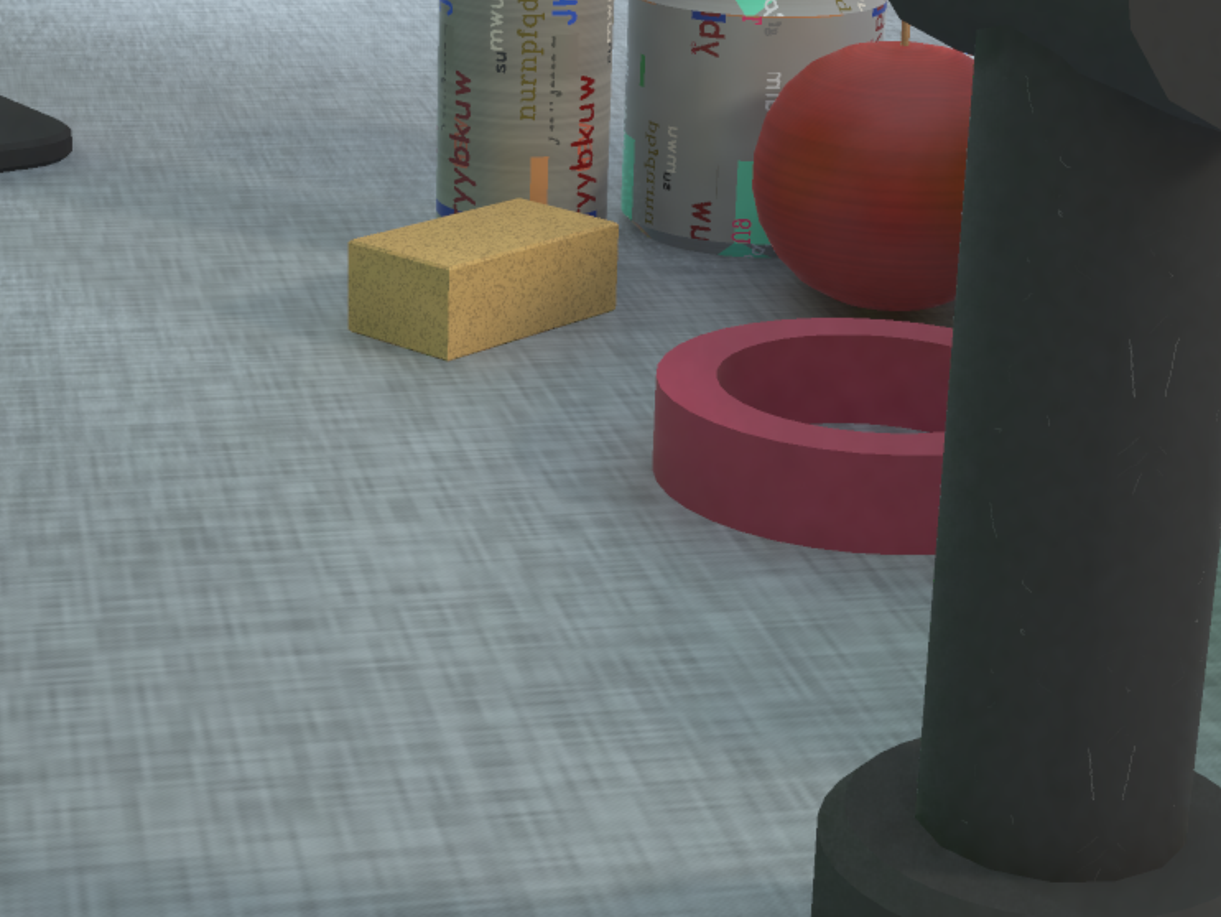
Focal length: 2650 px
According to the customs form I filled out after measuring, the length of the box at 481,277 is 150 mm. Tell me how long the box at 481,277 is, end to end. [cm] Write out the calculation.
True size ≈ 15.0 cm, as given
Answer: 15.0 cm
